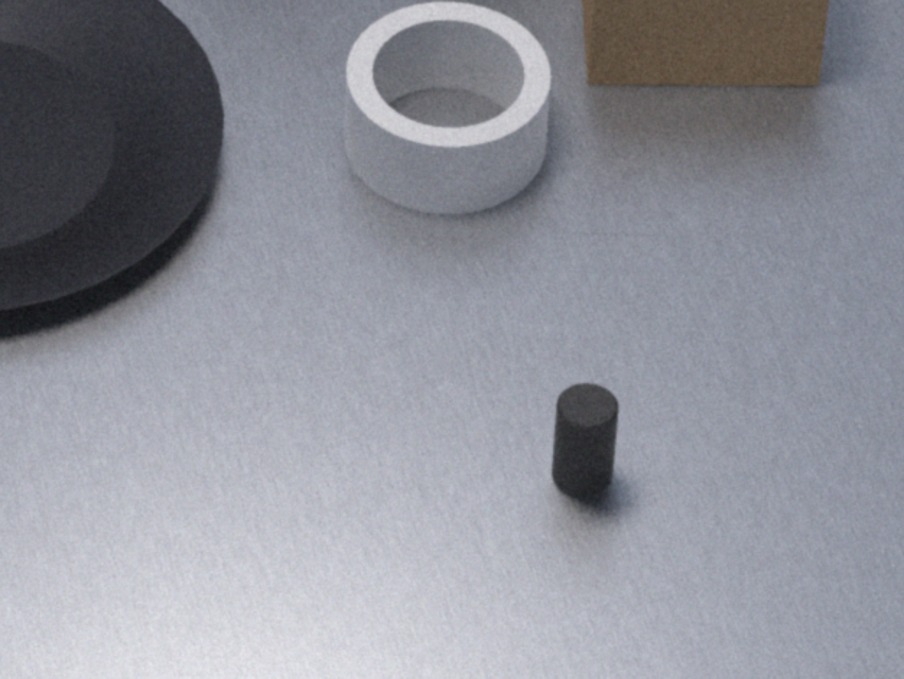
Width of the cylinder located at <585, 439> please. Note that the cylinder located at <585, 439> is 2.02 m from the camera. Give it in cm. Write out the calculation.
Distance = 202.0 cm, as given
Edge pixels: (555, 437), (615, 442)
Apparent size = sqrt((615 - 555)**2 + (442 - 437)**2) = 60 px
Focal length ~ 5400 px
True size = distance * apparent size / focal length = 202.0 * 60 / 5400 = 2.2 cm
